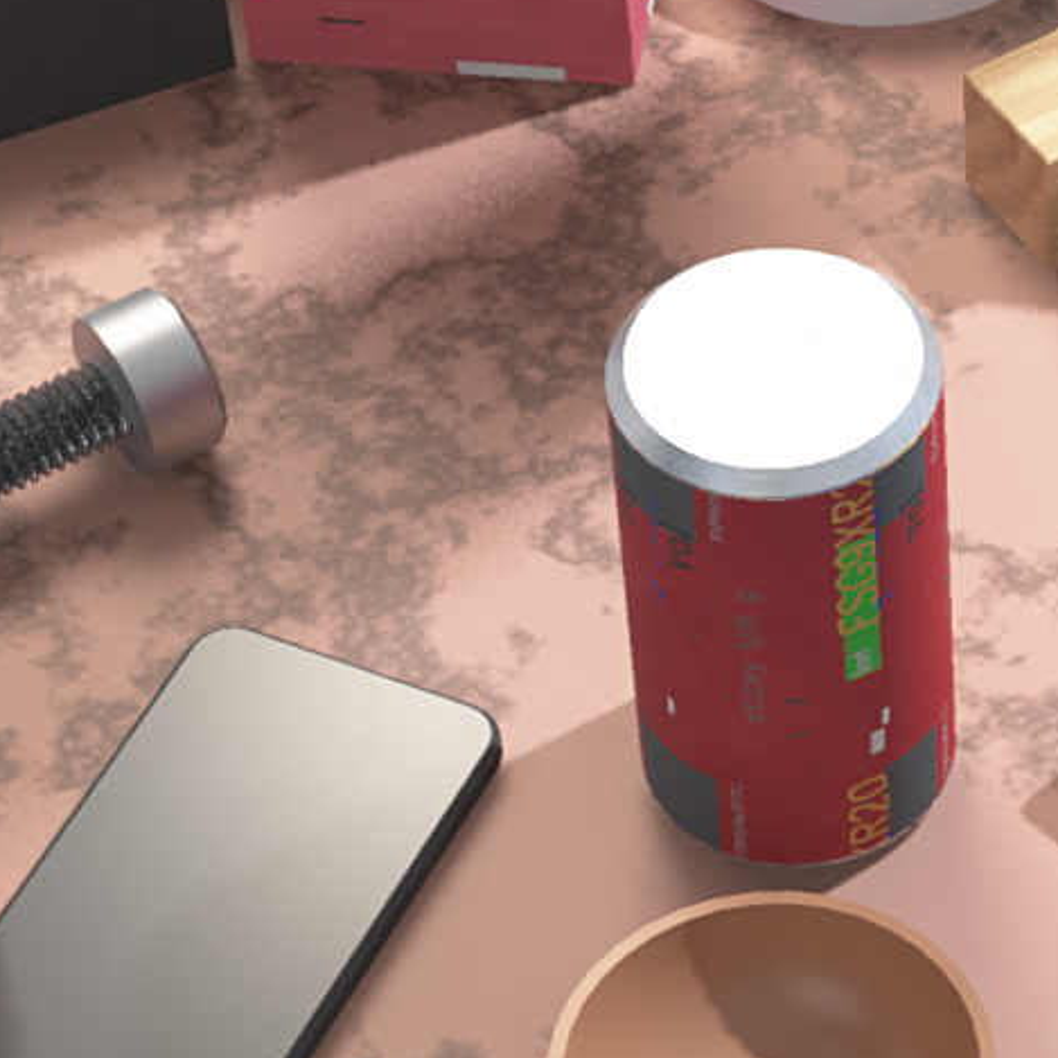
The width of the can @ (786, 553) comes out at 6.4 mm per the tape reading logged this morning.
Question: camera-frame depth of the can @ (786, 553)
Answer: 114.1 cm

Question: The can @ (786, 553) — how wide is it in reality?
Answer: I think there's been a mix-up: it looks like 6.4 cm, not 6.4 mm.

